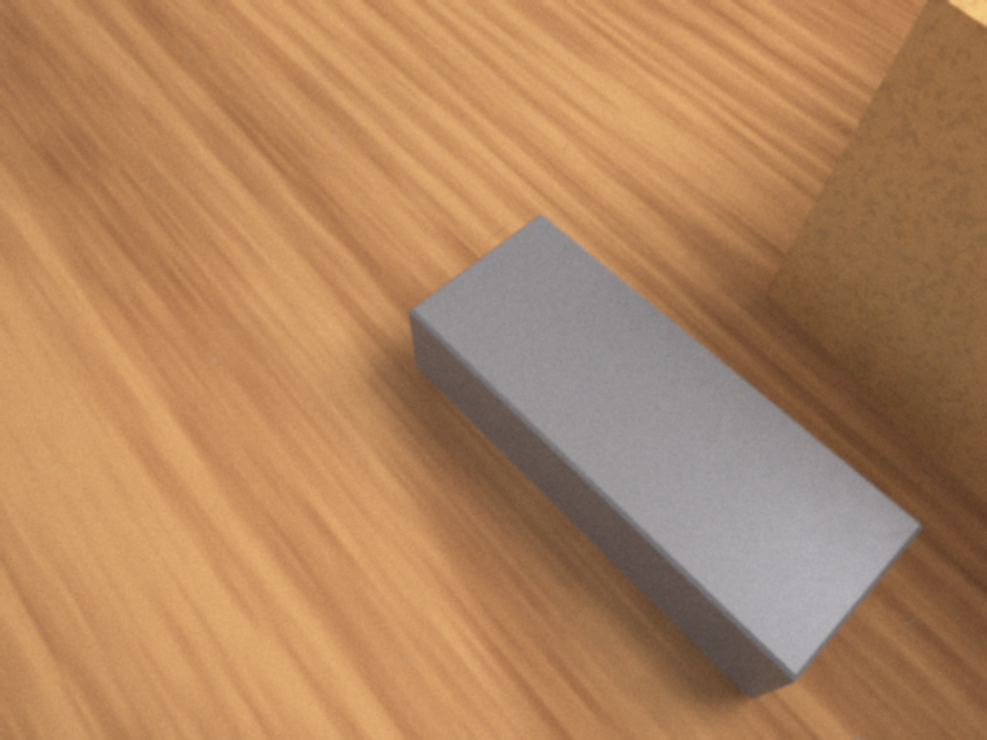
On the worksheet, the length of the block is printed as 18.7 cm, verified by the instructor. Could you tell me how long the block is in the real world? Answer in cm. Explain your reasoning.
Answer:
True size = 18.7 cm (your figure)
No estimate is needed, so the answer is 18.7 cm.
